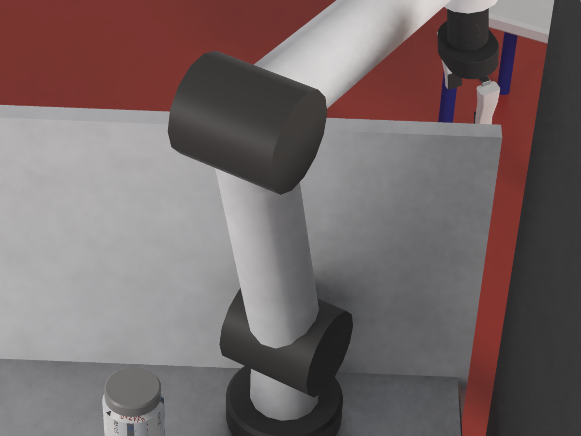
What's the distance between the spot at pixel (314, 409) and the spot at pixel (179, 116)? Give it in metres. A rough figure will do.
0.5 meters.
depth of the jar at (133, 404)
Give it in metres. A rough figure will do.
1.6 meters.
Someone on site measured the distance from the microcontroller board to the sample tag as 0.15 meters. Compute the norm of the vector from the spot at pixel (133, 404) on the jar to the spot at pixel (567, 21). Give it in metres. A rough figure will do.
0.5 meters.
